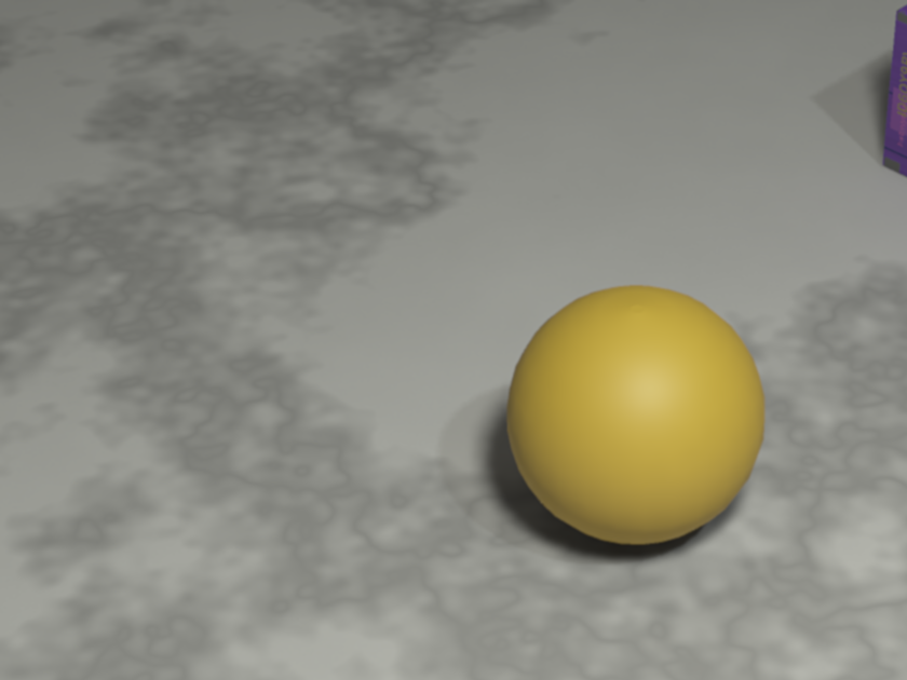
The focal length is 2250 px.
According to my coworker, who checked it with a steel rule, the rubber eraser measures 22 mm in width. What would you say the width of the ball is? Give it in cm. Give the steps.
Distance ~ 56.6 cm
Endpoints: (506, 414), (765, 414)
Size in the image = 765 - 506 = 259 px
True size = distance * size in the image / focal length = 56.6 * 259 / 2250 = 6.5 cm
